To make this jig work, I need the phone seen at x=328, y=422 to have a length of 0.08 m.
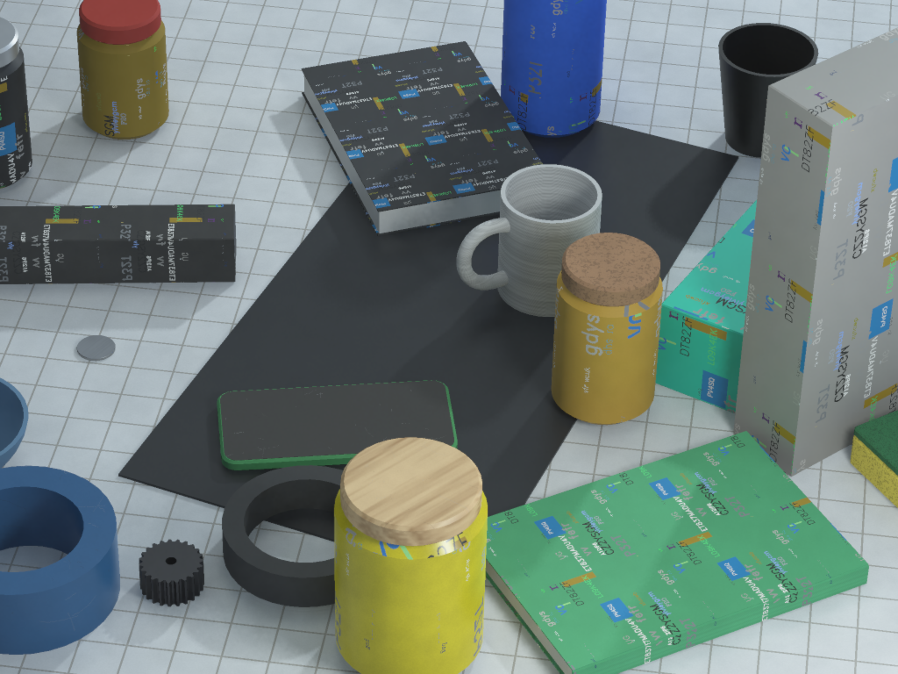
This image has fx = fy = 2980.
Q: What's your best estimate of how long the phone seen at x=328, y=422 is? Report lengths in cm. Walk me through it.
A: Distance from the camera ≈ 191.0 cm
Edges: (219, 431), (452, 418)
Apparent size = √((452 − 219)² + (431 − 418)²) = 233 px
True size = distance from the camera × apparent size / focal length = 191.0 × 233 / 2980 = 14.9 cm
